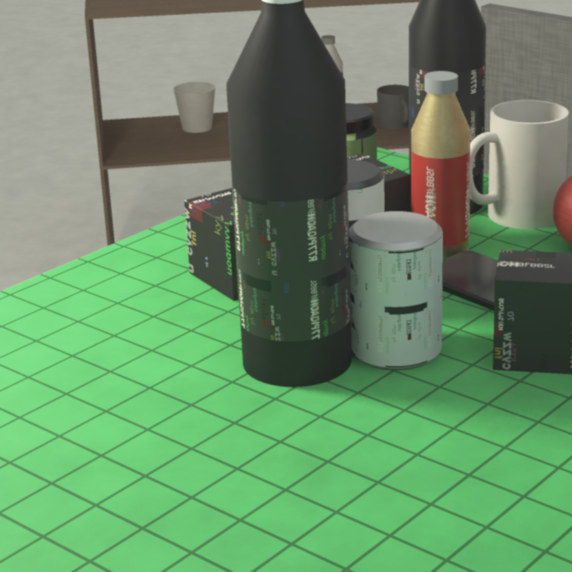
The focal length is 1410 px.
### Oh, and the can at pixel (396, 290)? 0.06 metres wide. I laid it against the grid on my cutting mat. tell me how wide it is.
It's 0.06 metres, as stated.

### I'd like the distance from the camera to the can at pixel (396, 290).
0.906 metres.

